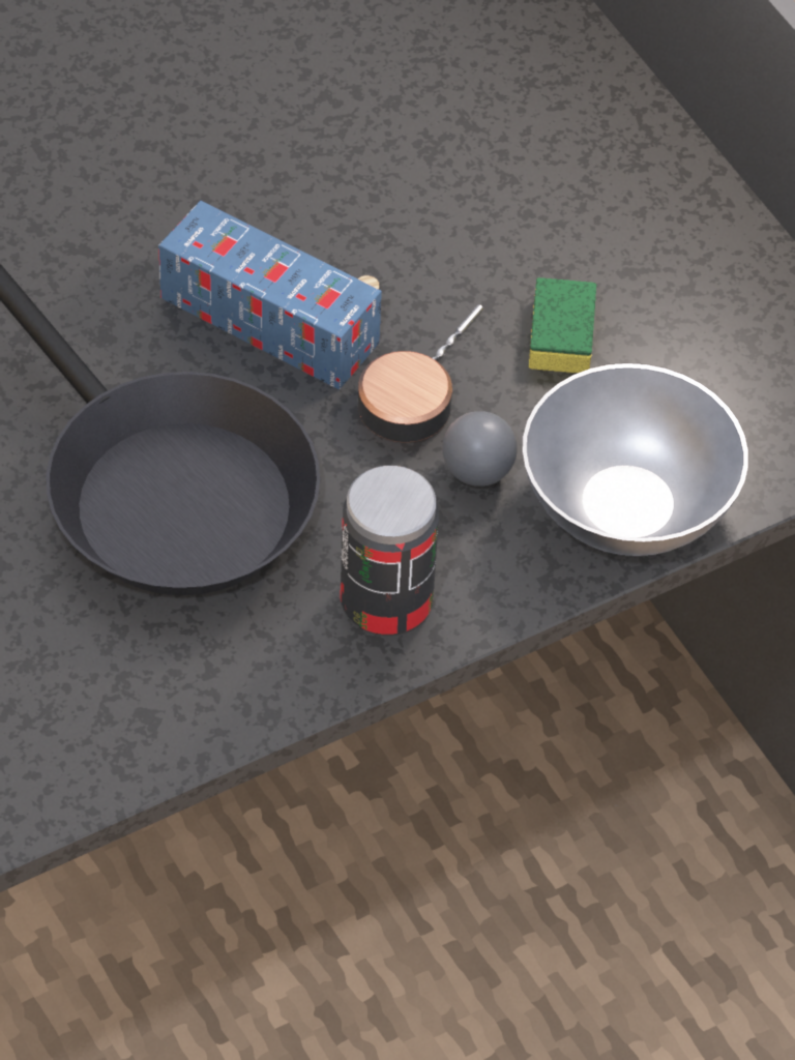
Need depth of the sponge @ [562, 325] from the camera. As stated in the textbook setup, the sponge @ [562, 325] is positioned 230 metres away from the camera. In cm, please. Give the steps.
230 metres can't be right, so I'll go by the picture.
Real size ≈ 5.5 cm
Endpoints: (532, 322), (592, 328)
Size in the image = √((592 - 532)² + (328 - 322)²) = 60 px
Focal length ≈ 3180 px
Depth = focal length · real size / size in the image = 3180 · 5.5 / 60 = 291.5 cm
